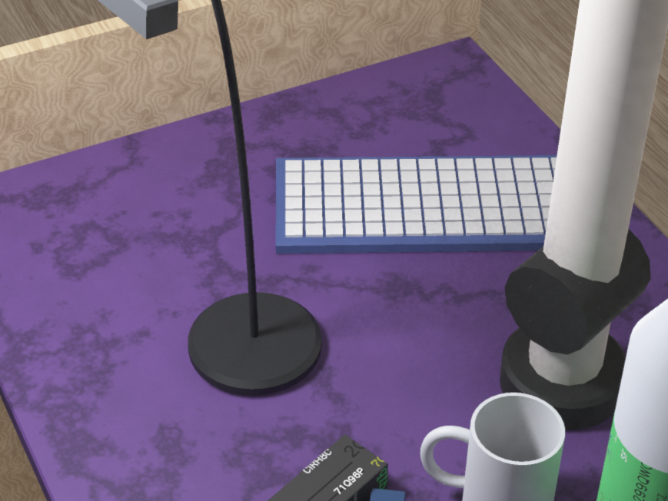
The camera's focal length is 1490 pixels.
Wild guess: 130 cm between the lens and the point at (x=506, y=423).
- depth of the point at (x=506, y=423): 117.5 cm
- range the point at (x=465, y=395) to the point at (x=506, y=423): 11.1 cm
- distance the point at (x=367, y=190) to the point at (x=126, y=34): 28.3 cm
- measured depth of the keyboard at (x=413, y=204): 144.1 cm
